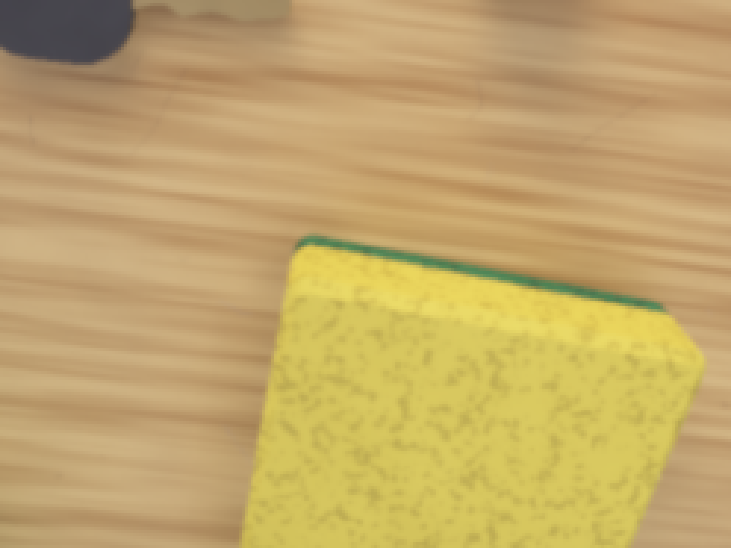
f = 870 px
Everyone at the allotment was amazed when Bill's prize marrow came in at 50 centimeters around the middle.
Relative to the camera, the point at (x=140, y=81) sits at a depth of 15.4 centimeters.
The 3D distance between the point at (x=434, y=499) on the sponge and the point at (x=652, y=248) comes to 6.3 centimeters.
